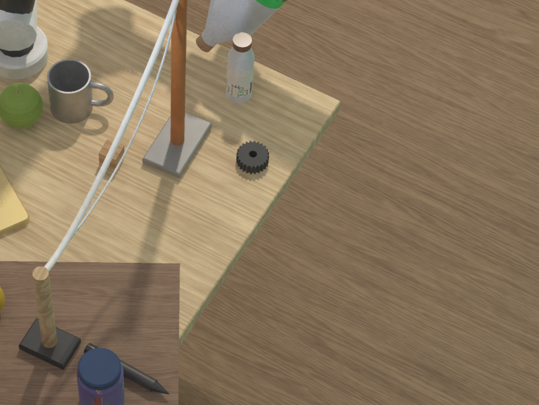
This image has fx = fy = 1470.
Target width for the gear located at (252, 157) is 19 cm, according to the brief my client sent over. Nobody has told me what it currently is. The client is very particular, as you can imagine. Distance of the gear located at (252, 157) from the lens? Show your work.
Actual size: about 5.1 cm
Endpoints: (236, 157), (268, 157)
Size in the image = 268 - 236 = 32 px
Depth = focal length * actual size / size in the image = 1470 * 5.1 / 32 = 234.3 cm
